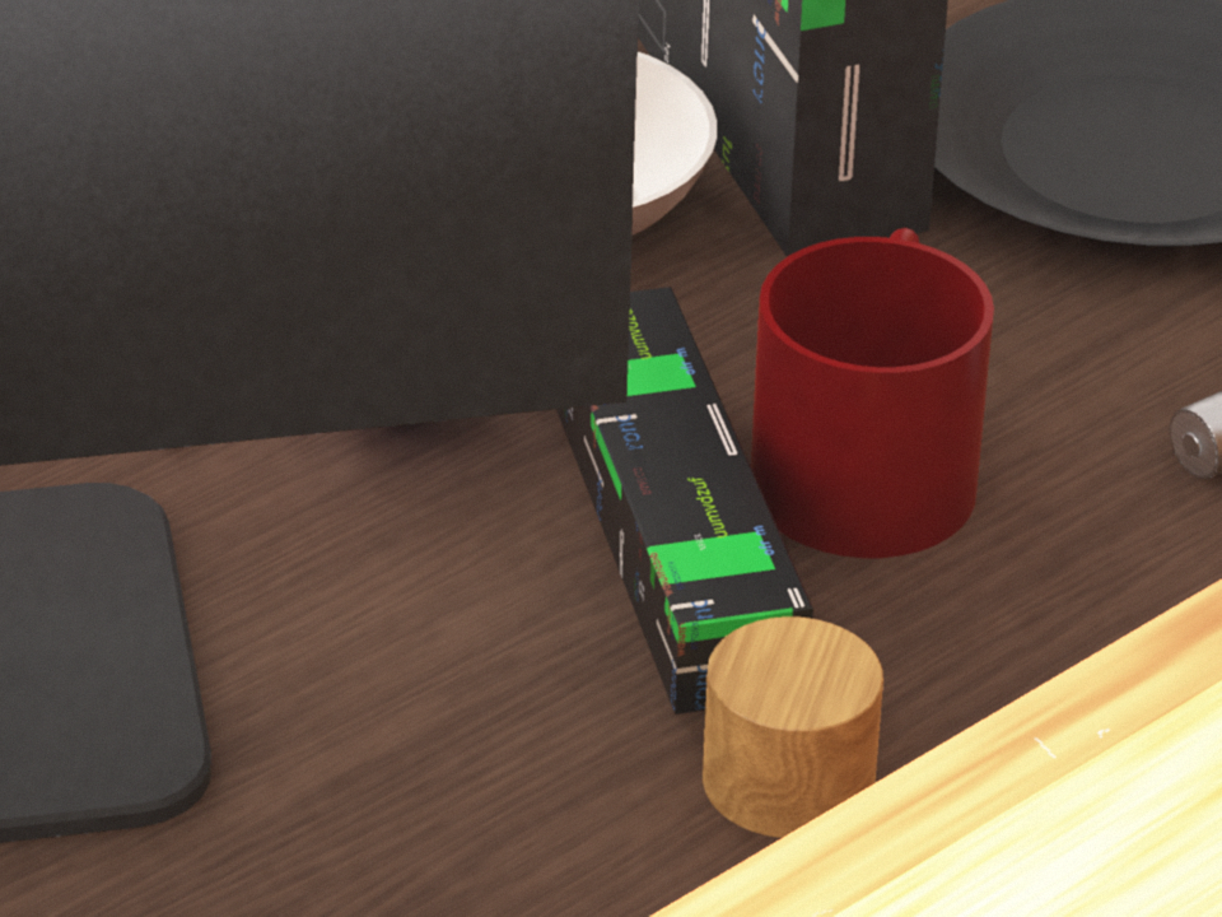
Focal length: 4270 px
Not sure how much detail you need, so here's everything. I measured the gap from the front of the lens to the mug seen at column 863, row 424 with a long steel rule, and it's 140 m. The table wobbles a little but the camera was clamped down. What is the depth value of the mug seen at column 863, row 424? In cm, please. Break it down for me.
140 m can't be right, so I'll go by the picture.
Physical size ~ 11.1 cm
Edges: (863, 557), (880, 237)
Size in the image = sqrt((880 - 863)**2 + (557 - 237)**2) = 320 px
Depth = focal length * physical size / size in the image = 4270 * 11.1 / 320 = 148.1 cm
